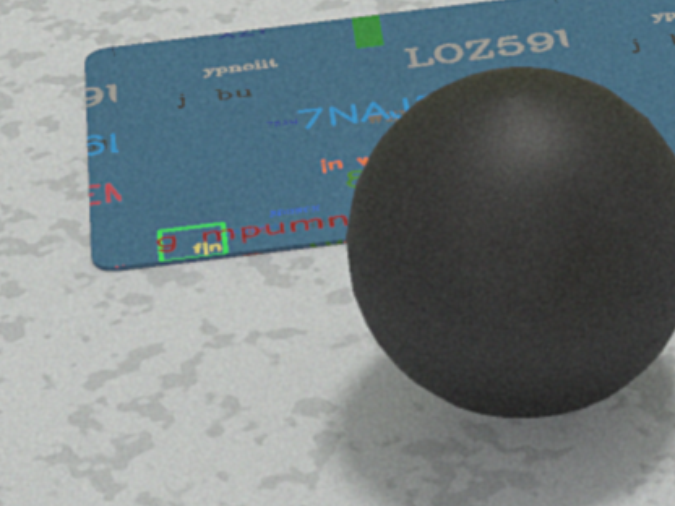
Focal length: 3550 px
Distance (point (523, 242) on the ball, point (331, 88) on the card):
93 mm
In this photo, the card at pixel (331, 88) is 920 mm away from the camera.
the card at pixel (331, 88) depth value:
920 mm
